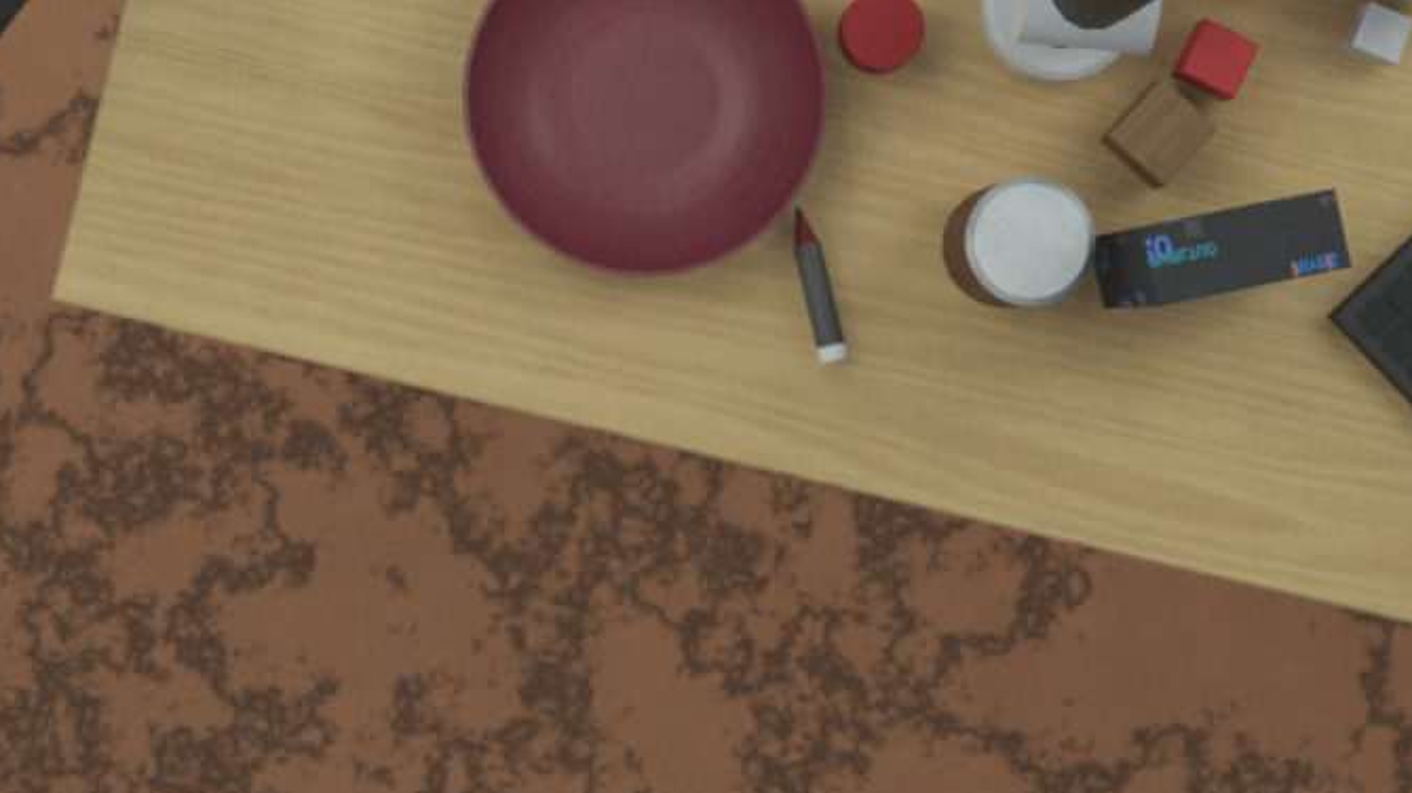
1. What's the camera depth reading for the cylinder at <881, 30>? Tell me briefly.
Somewhere near 182 cm.
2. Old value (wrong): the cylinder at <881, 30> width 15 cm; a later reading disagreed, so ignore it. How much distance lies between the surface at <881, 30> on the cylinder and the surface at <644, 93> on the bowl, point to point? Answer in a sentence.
It comes to 13 cm.
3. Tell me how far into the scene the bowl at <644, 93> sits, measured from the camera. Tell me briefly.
185 cm, roughly.
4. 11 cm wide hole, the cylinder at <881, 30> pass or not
yes
